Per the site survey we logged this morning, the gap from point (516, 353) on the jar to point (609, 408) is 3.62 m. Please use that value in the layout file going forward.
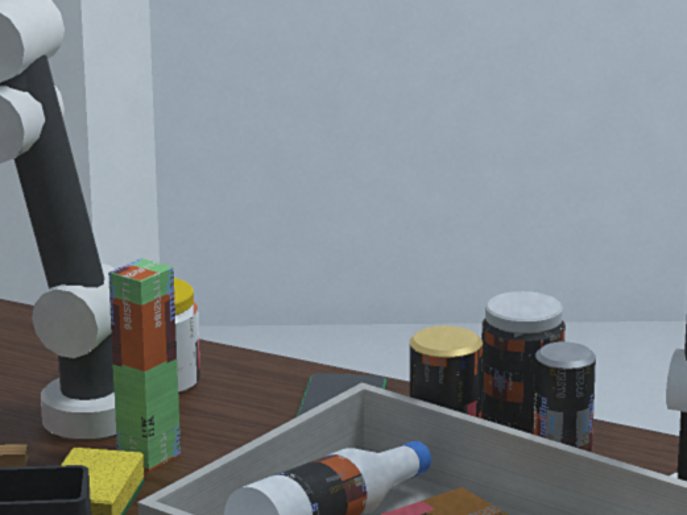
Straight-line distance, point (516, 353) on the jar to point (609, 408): 3.62 m.
